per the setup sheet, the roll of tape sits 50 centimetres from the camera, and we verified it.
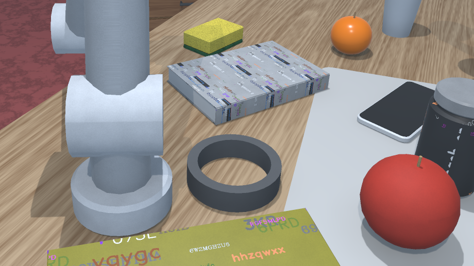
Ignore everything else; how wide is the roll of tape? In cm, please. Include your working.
Depth = 50.0 cm (your figure)
Endpoints: (187, 172), (280, 174)
Apparent span = √((280 − 187)² + (174 − 172)²) = 93 px
Focal length ≈ 500 px
Actual span = depth × apparent span / focal length = 50.0 × 93 / 500 = 9.3 cm
